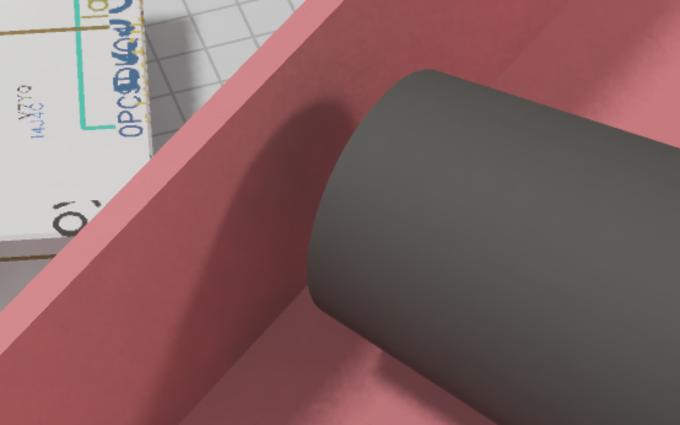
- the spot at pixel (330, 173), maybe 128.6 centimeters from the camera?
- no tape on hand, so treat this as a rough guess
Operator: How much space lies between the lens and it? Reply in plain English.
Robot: The camera depth at the spot at pixel (330, 173) is 103.3 centimeters.
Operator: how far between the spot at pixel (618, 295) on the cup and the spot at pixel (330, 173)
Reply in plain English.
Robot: Between the spot at pixel (618, 295) on the cup and the spot at pixel (330, 173), the distance is 10.3 centimeters.
